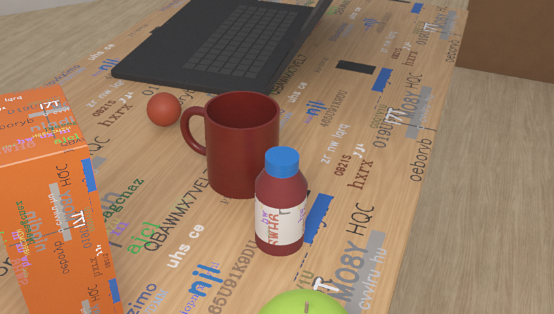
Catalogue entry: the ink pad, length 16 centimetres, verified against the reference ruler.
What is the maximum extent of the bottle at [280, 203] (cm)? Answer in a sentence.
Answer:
The overall length of the bottle at [280, 203] works out to 10.6 centimetres.
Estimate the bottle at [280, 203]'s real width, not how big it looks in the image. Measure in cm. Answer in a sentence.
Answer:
Edge to edge, the bottle at [280, 203] spans 4.6 centimetres.
